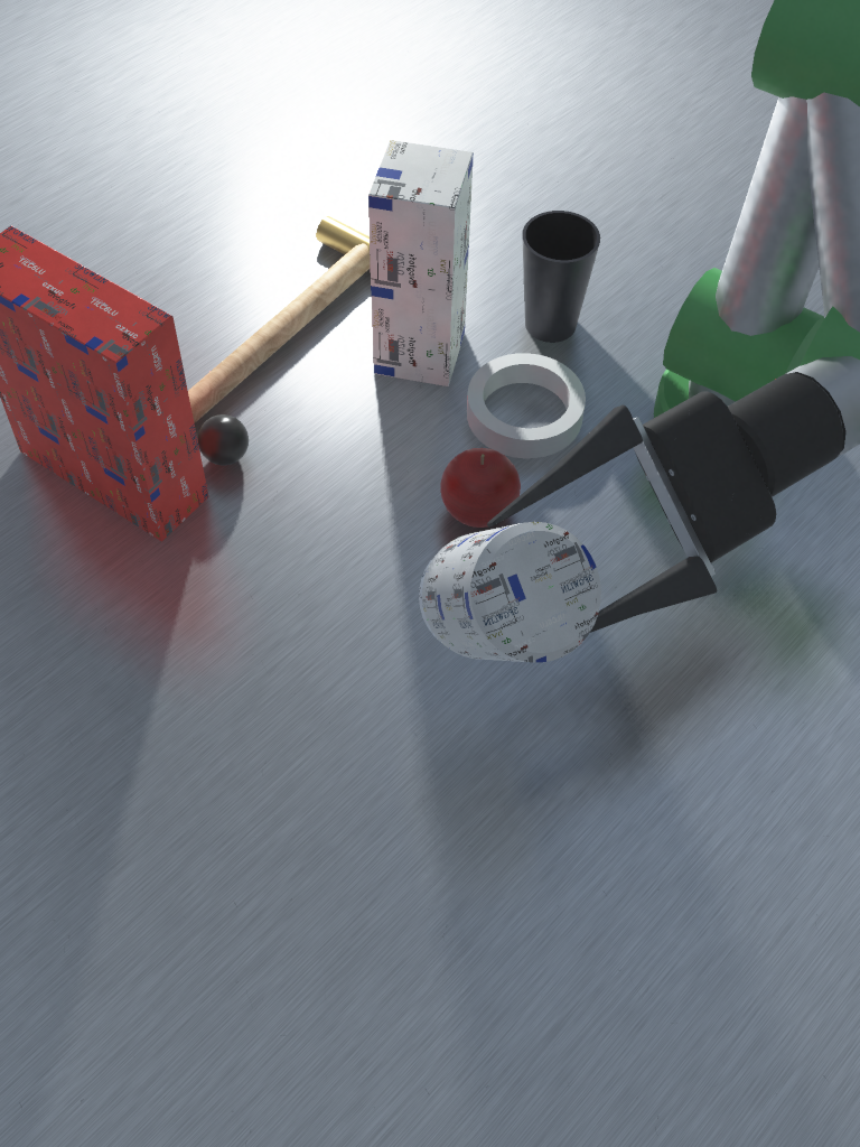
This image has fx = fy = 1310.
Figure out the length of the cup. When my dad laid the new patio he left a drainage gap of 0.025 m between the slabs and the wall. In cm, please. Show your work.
Distance from the camera ≈ 117.9 cm
Endpoints: (561, 211), (561, 341)
Size in pixels = 341 - 211 = 130 px
True size = distance from the camera · size in pixels / focal length = 117.9 · 130 / 1310 = 11.7 cm
